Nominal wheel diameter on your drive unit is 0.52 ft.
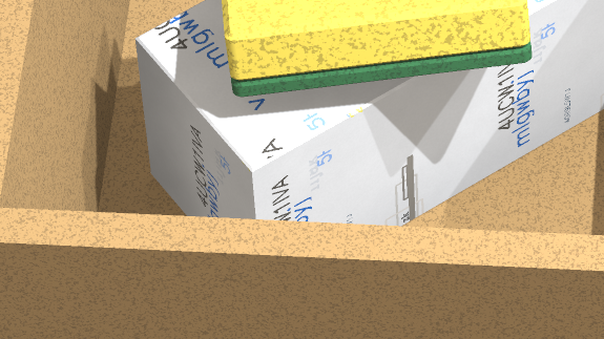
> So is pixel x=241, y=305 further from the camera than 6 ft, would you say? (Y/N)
N
